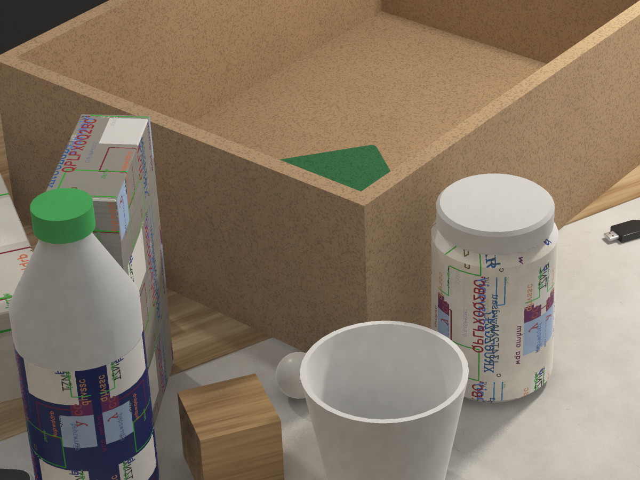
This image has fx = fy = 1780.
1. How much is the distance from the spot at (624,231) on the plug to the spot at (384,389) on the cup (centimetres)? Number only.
26
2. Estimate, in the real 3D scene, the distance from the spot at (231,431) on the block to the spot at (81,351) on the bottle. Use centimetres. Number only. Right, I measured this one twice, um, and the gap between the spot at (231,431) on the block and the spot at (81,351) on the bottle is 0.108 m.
10.8
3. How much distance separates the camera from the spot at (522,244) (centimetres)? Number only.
95
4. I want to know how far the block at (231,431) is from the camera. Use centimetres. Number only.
92.6
